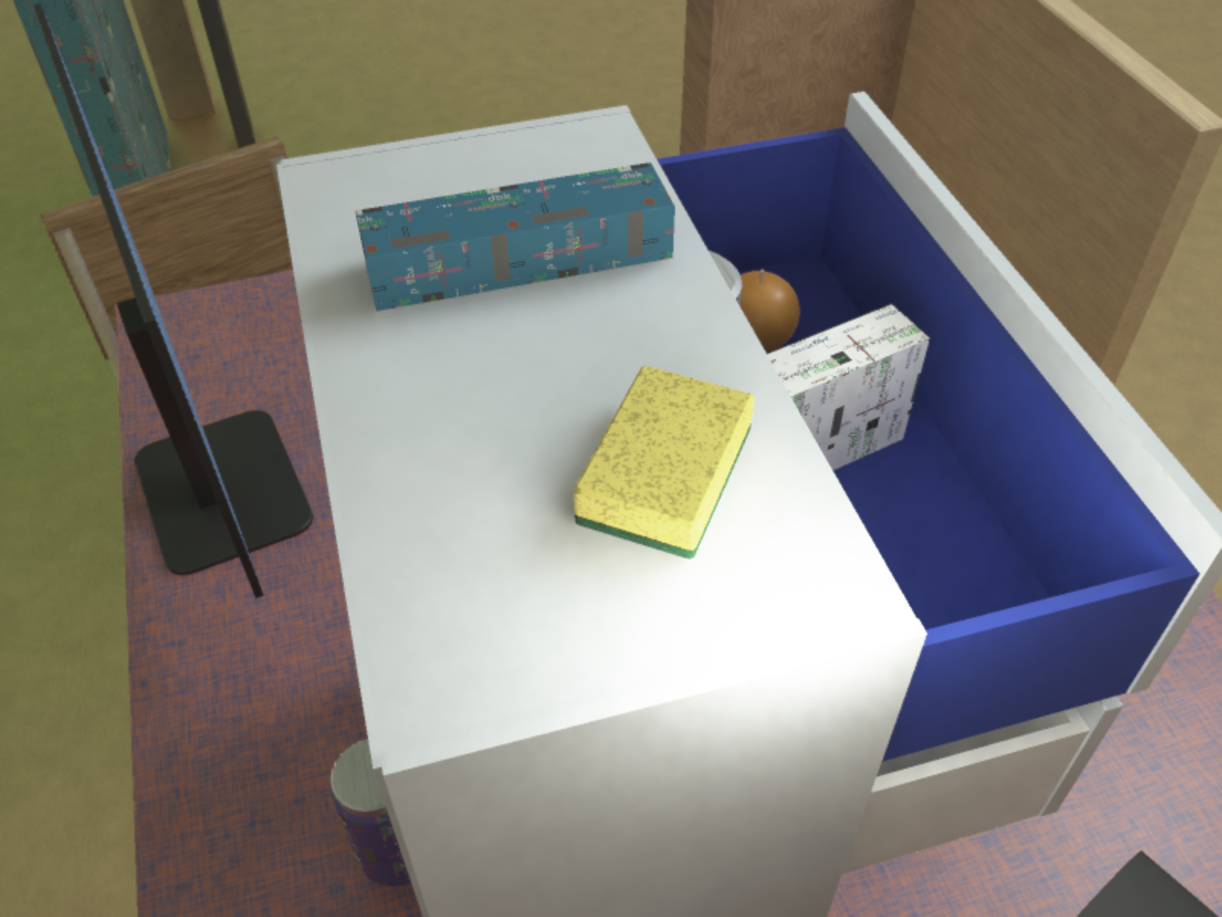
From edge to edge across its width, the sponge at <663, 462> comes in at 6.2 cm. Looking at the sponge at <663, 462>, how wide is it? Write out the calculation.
Actual size ~ 6.2 cm (as stated)
No estimate is needed, so the answer is 6.2 cm.
